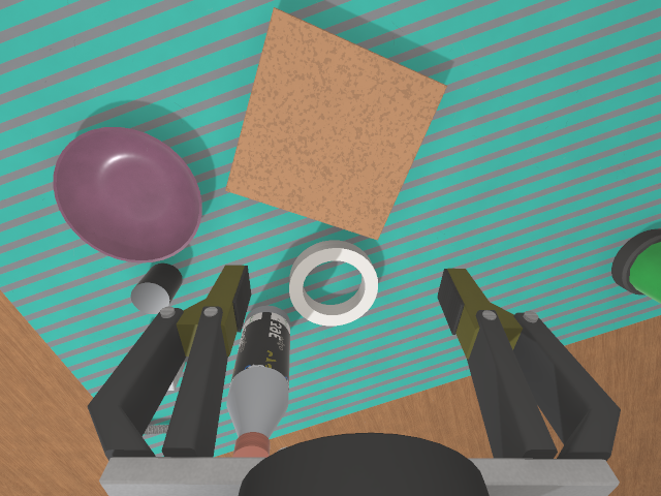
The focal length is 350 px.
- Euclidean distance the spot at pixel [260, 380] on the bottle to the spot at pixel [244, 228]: 169 millimeters
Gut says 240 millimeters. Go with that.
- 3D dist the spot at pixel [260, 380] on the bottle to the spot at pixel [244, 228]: 169 millimeters
